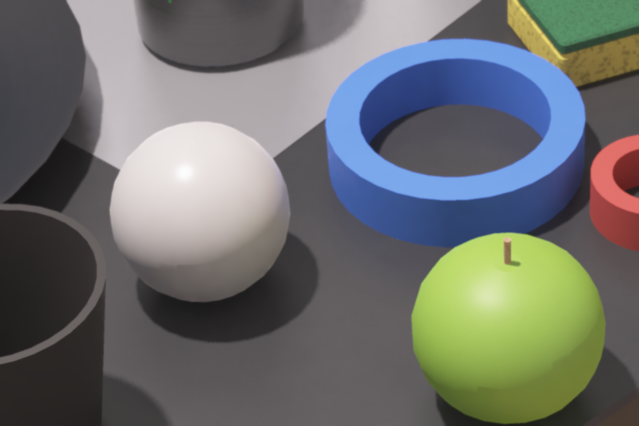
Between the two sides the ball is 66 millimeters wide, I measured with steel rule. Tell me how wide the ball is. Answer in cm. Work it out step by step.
True span: about 6.6 cm (as stated)
No estimate is needed, so the answer is 6.6 cm.
